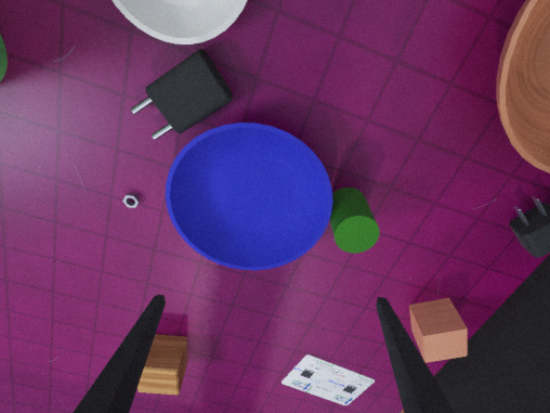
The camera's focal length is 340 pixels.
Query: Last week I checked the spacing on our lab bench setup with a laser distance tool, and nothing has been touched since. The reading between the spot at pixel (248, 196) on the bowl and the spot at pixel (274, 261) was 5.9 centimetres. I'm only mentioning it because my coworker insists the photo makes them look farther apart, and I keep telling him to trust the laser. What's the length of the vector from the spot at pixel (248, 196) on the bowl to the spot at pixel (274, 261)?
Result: 5.9 centimetres
